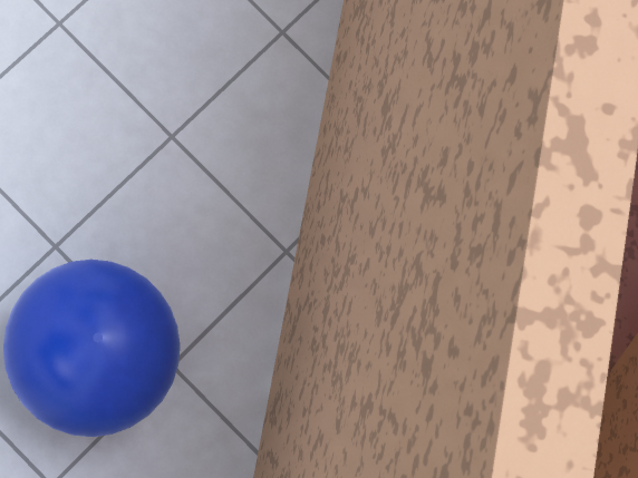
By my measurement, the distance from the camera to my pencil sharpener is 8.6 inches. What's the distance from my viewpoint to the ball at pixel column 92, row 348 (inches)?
11.8
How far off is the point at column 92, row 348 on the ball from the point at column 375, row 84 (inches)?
3.2
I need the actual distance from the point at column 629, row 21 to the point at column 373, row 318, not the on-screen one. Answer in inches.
3.3
